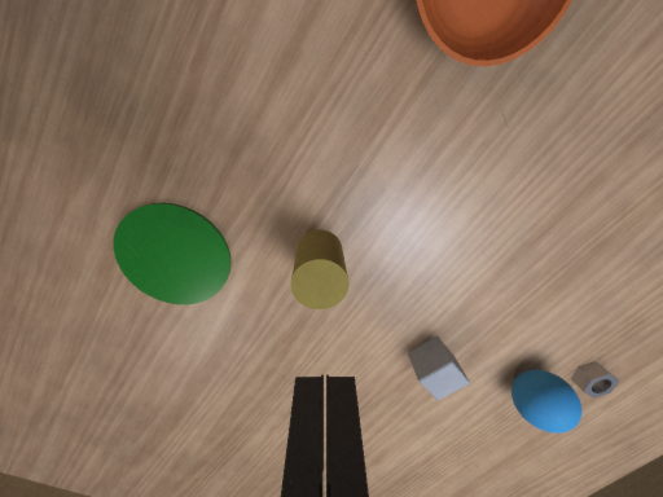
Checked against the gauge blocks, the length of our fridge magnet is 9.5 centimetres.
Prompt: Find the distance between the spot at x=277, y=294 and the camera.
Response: Seen from the camera, the spot at x=277, y=294 lies at a depth of 24.9 centimetres.

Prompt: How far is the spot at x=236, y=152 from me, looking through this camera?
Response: The camera sees the spot at x=236, y=152 at a depth of 19.9 centimetres.

